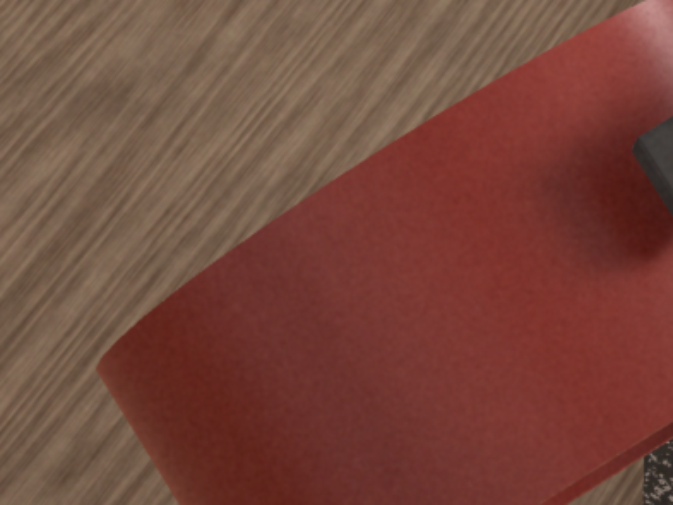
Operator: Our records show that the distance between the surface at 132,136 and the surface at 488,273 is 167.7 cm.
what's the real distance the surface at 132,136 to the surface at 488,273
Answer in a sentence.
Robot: Measured point to point, the surface at 132,136 and the surface at 488,273 are 167.7 cm apart.
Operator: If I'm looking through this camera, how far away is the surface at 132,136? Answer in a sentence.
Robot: The distance between the lens and the surface at 132,136 is 225.3 cm.
